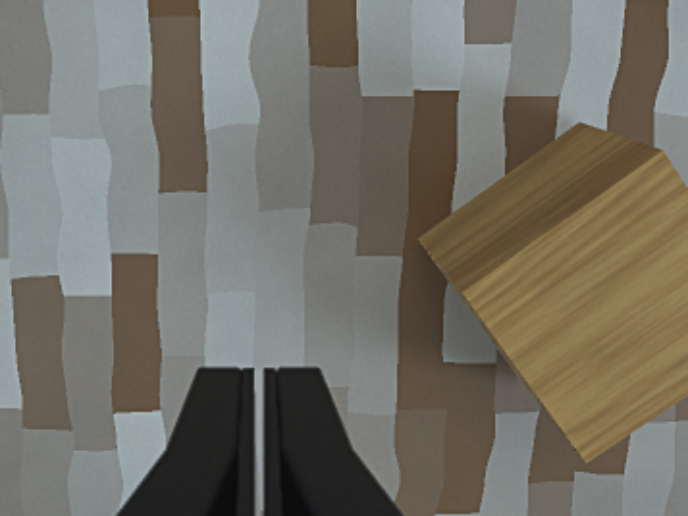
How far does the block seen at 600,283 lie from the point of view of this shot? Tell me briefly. Roughly 0.226 metres.
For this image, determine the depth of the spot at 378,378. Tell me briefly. The depth is 0.28 metres.
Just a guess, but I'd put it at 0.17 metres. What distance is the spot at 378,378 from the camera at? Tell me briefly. That's 0.28 metres.
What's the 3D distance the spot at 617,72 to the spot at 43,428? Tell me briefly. Close to 0.177 metres.
